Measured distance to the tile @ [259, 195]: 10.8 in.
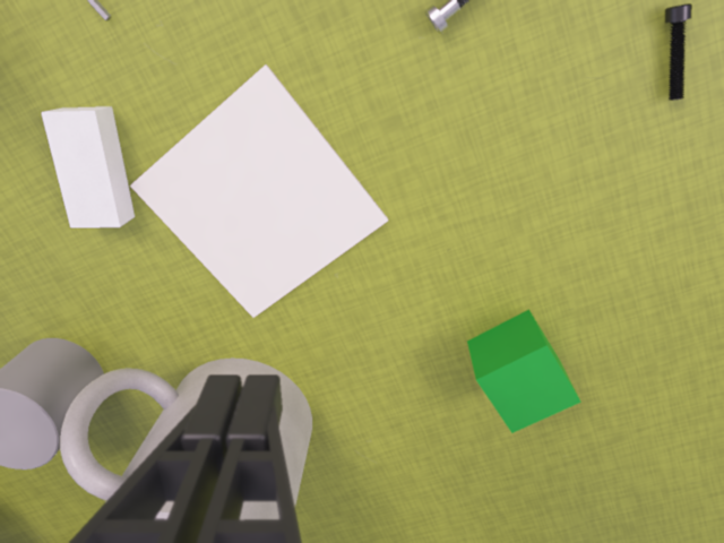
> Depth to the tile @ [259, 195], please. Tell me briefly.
10.8 in, going by the figure you gave.
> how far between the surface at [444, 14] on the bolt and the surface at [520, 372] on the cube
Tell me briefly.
6.6 in
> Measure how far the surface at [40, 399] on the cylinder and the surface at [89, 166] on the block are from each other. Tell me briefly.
4.8 in
